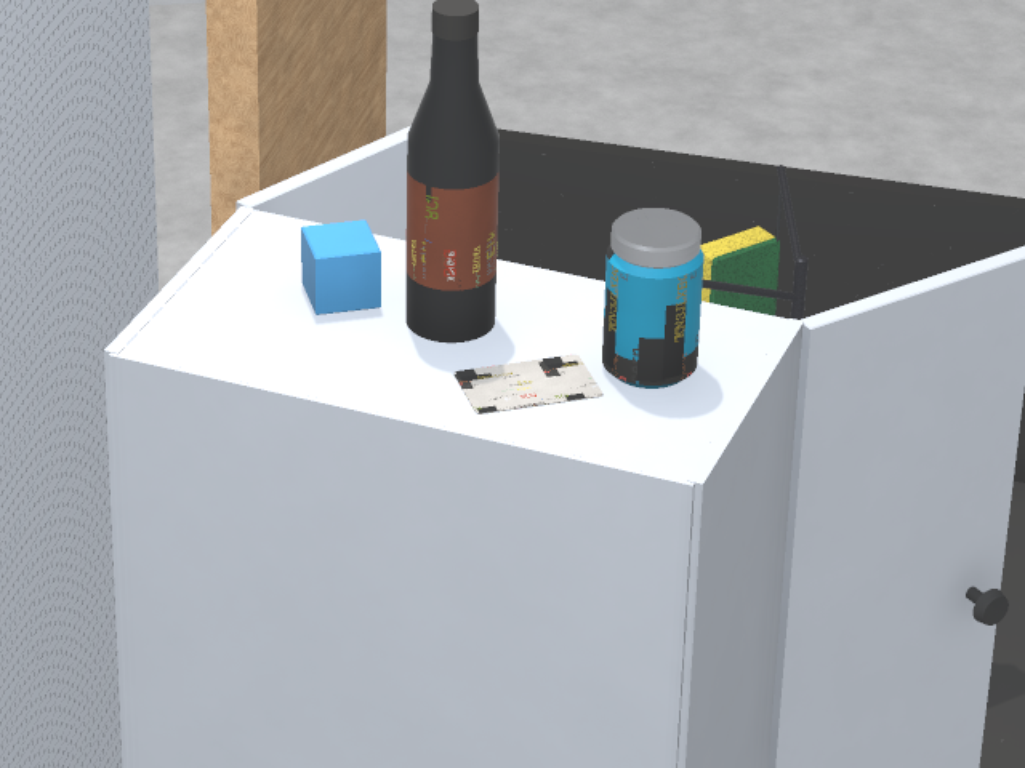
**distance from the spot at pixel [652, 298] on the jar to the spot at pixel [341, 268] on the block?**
0.2 m

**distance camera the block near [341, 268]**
2.3 m

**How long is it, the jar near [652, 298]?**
0.1 m

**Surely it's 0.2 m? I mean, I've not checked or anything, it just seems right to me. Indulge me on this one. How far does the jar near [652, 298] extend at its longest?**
0.1 m

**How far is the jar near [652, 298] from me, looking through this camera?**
2.2 m

